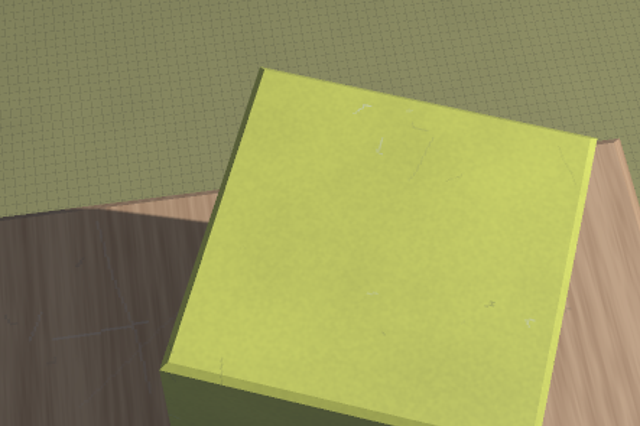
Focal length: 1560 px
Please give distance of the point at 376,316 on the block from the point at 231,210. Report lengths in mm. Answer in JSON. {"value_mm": 27}
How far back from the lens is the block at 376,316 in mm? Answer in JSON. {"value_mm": 217}
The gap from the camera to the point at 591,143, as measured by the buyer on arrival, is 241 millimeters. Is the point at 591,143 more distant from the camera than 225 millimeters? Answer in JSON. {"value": true}
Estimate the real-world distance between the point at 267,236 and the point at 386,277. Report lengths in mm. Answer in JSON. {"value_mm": 19}
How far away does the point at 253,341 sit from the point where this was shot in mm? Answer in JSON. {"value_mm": 224}
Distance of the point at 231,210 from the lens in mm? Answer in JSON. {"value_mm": 234}
